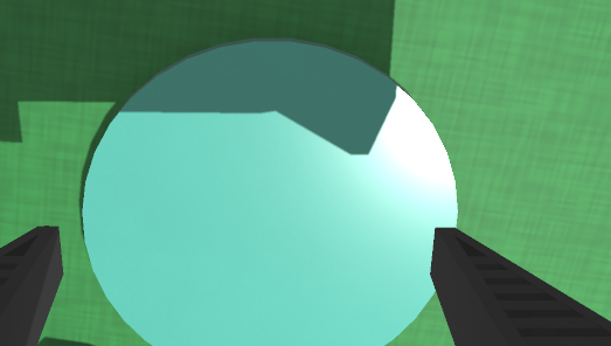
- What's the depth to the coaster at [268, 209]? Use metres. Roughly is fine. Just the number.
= 0.2
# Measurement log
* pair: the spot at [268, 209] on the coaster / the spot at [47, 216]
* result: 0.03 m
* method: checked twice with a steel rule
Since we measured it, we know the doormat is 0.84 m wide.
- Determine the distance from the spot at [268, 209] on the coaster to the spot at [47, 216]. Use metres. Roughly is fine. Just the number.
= 0.03
